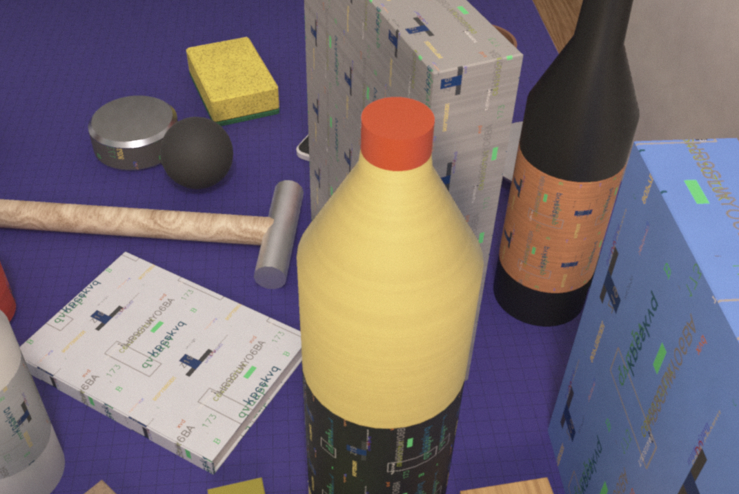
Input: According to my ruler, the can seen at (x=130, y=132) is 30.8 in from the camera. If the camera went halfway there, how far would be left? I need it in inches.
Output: 15.4 in
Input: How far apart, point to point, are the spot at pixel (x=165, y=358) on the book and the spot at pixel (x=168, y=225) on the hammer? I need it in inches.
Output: Approx. 5.6 in
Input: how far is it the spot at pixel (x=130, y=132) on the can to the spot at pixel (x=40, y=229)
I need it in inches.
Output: Approx. 5 in
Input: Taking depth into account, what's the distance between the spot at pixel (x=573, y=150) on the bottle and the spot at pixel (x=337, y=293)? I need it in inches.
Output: Approx. 9.9 in
